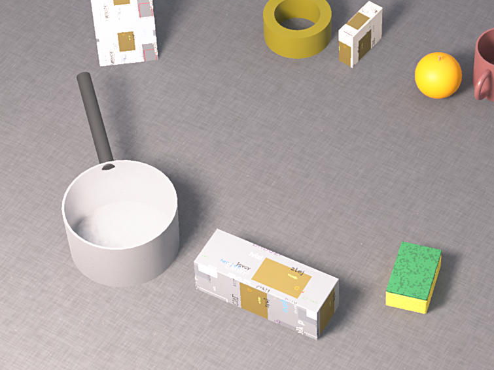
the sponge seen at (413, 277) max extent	0.3 feet
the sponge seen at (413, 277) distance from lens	9.1 feet
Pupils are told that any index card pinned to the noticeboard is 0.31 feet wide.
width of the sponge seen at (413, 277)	0.2 feet
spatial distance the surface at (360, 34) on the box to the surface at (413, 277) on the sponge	1.6 feet
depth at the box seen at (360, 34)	10 feet
